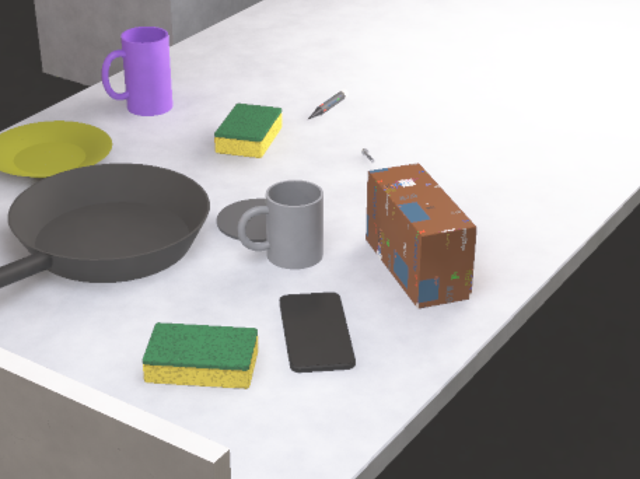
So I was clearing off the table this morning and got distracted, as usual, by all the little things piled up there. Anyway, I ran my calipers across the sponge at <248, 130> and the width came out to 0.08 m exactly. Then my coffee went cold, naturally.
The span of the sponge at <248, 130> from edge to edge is 0.08 m.
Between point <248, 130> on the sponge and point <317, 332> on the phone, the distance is 0.48 m.
